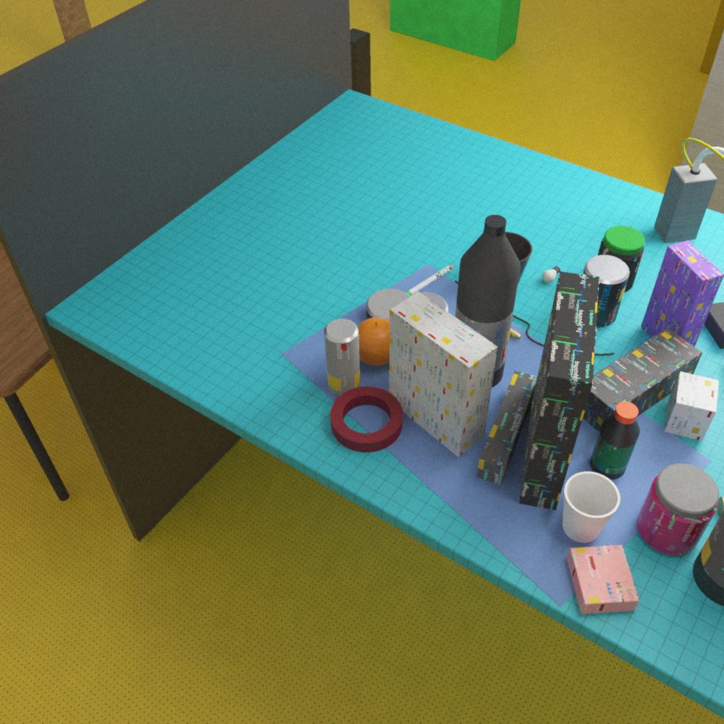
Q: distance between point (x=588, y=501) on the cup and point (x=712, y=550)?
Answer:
about 173 millimetres
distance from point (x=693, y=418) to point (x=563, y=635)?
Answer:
about 848 millimetres
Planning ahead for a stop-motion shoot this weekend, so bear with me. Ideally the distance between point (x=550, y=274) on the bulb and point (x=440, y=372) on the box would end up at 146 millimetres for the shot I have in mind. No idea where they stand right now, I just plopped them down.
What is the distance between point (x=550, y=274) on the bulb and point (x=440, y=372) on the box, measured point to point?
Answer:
about 446 millimetres
